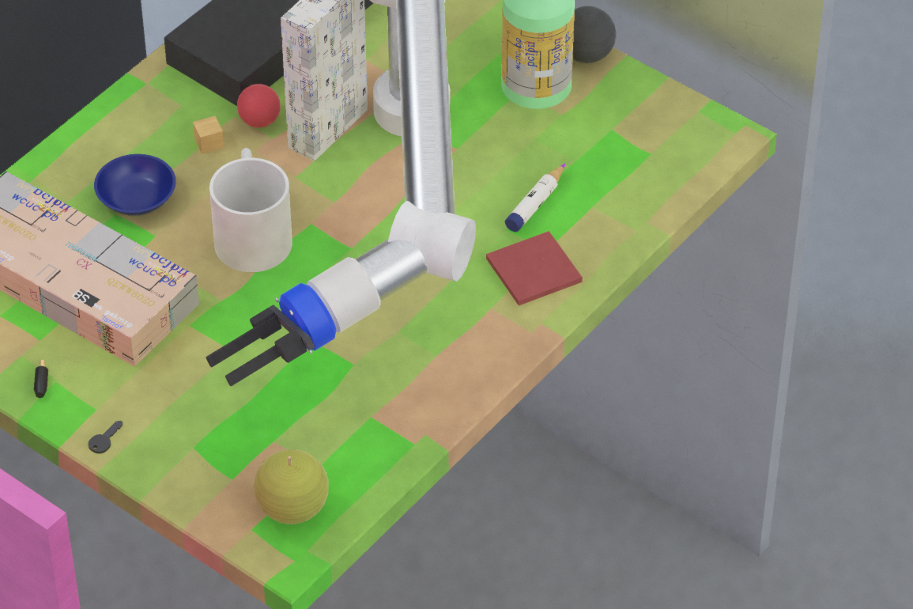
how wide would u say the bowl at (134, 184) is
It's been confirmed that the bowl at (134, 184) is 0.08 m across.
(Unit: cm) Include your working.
True span = 8.0 cm (your figure)
There's nothing to calculate: the width is 8.0 cm.
